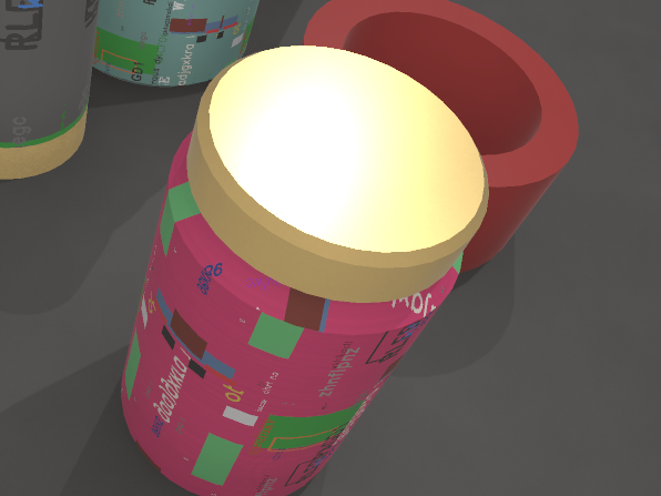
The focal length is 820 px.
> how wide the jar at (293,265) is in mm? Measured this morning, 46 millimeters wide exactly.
46 millimeters
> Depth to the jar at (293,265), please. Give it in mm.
Around 115 millimeters
